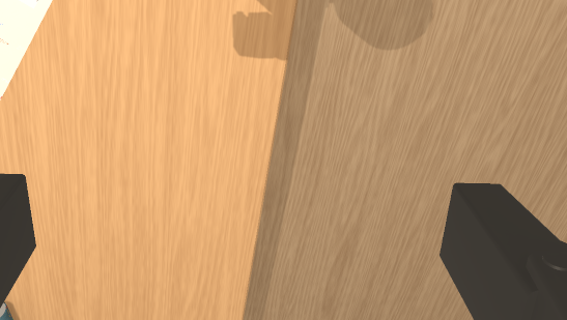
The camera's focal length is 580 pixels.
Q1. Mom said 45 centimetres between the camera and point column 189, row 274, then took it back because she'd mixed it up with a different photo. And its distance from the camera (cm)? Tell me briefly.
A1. 64.2 centimetres.

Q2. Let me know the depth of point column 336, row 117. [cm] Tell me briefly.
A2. Its depth is about 144.6 centimetres.

